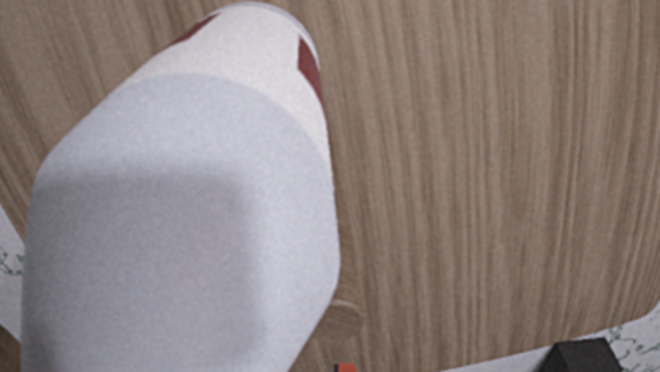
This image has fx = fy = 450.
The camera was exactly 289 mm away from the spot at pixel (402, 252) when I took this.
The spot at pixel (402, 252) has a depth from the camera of 289 mm.
